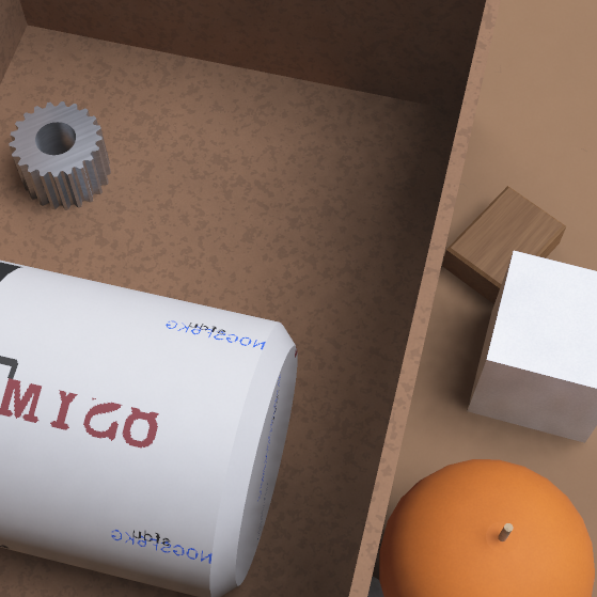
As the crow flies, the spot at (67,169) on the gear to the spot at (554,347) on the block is 19.3cm.
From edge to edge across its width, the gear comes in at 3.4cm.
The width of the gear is 3.4cm.
